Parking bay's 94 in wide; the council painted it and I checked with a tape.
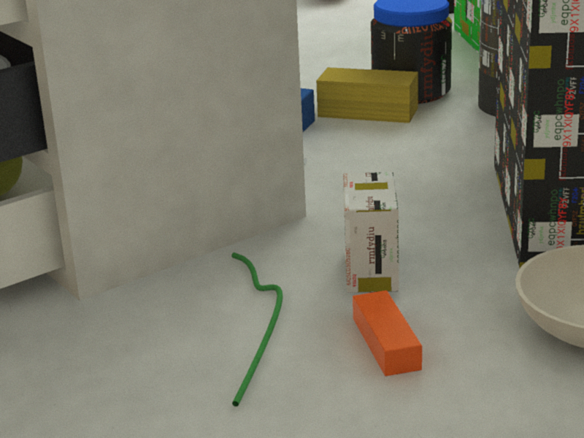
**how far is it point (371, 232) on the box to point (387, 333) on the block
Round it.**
approx. 4 in

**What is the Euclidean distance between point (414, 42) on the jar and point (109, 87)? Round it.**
approx. 17 in

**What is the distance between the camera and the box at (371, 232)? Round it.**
approx. 32 in

